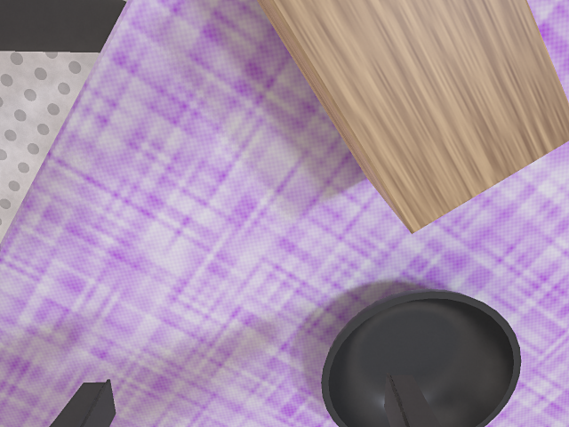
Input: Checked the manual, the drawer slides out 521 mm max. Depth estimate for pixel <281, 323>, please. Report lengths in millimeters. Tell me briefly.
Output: Looks like 187 mm.
